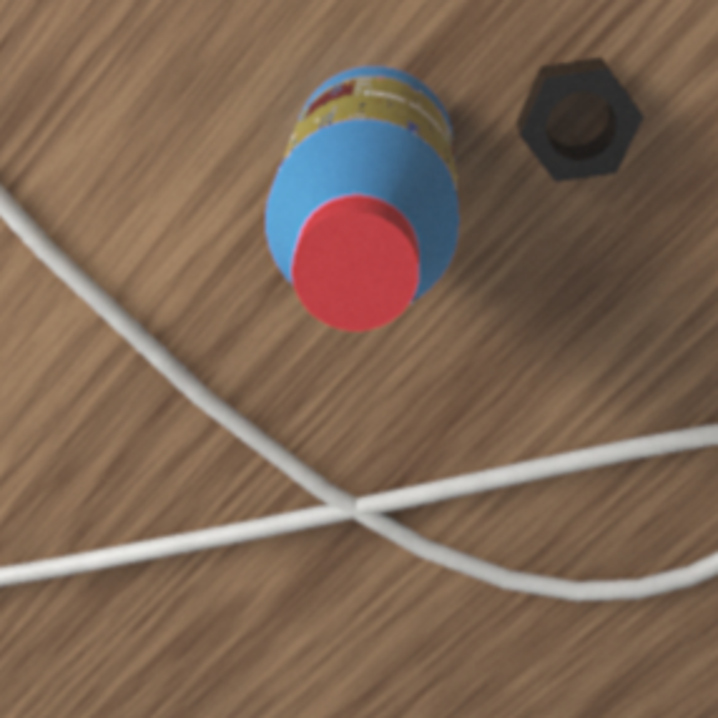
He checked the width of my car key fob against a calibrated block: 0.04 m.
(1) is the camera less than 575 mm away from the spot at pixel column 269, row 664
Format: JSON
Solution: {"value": true}
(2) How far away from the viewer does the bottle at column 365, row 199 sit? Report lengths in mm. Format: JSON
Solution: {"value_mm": 290}
